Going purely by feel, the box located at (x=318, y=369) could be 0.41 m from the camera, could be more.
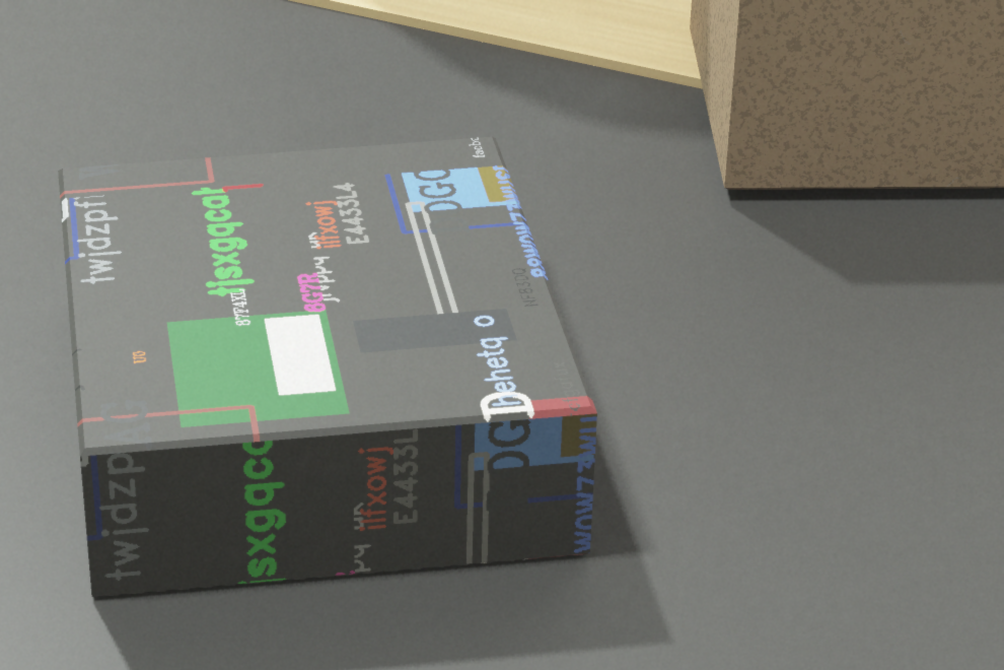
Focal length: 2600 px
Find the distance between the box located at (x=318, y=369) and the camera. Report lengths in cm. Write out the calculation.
Physical size ≈ 7.4 cm
Edges: (74, 383), (570, 341)
Size in the image = √((570 - 74)² + (383 - 341)²) = 498 px
Depth = focal length · physical size / size in the image = 2600 · 7.4 / 498 = 38.6 cm
